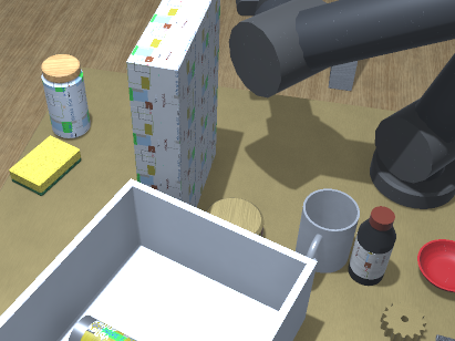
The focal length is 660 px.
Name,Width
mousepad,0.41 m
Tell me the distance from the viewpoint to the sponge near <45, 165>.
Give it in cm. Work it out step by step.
Real size: about 9.6 cm
Edge pixels: (22, 185), (70, 145)
Size in pixels = sqrt((70 - 22)^2 + (185 - 145)^2) = 62 px
Depth = focal length * real size / size in pixels = 660 * 9.6 / 62 = 102.2 cm
